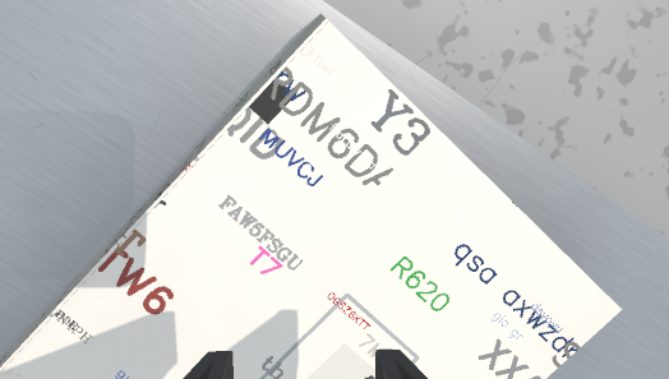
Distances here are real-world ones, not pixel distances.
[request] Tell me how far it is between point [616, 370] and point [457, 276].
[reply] I'd say 89 mm.
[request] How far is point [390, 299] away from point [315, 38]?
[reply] About 79 mm apart.
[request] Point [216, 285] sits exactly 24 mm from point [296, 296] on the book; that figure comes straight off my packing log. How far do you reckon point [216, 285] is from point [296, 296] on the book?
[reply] 24 mm, going by the figure you gave.
